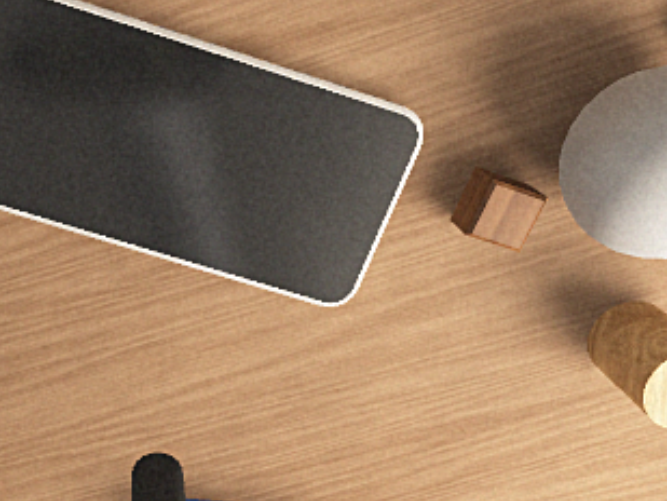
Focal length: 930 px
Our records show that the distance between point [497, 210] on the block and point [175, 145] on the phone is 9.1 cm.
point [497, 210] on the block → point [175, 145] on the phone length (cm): 9.1
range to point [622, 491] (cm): 33.6
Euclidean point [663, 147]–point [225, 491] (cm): 16.5
